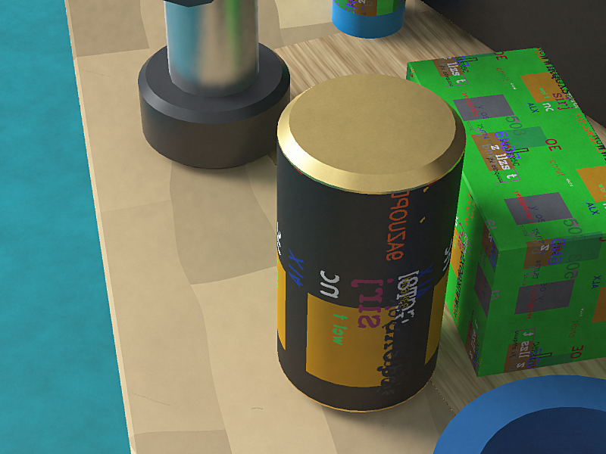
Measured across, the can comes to 64 mm.
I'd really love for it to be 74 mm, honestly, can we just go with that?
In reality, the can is 64 mm wide.
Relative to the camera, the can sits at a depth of 407 mm.
